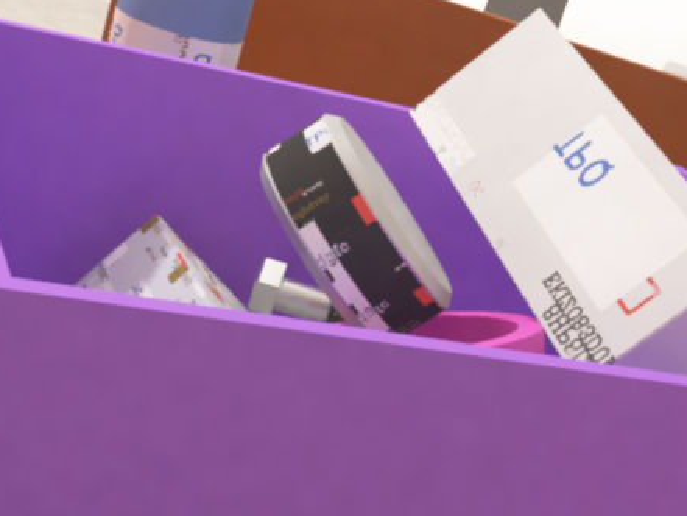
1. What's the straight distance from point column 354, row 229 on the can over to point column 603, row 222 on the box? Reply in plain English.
Taking depth into account, point column 354, row 229 on the can and point column 603, row 222 on the box are 10 centimetres apart.
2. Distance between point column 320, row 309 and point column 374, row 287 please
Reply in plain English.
The Euclidean distance from point column 320, row 309 to point column 374, row 287 measures 15 centimetres.
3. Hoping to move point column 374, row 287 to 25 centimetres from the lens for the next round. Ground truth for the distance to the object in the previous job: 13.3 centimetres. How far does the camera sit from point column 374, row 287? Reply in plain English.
Point column 374, row 287 has a depth from the camera of 49.1 centimetres.
